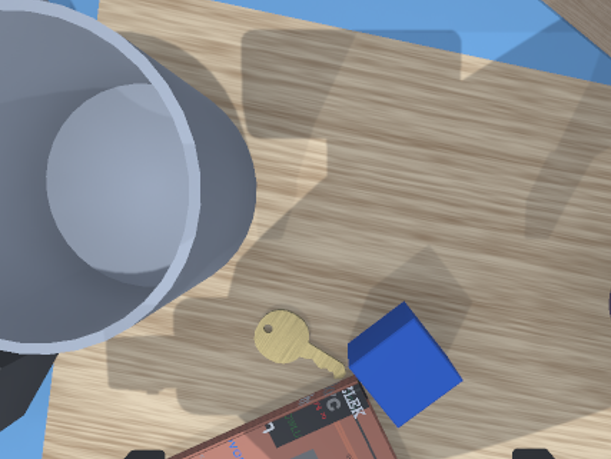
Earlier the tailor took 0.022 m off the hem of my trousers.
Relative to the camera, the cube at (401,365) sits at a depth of 0.184 m.
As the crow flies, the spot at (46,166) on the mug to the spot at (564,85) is 0.216 m.
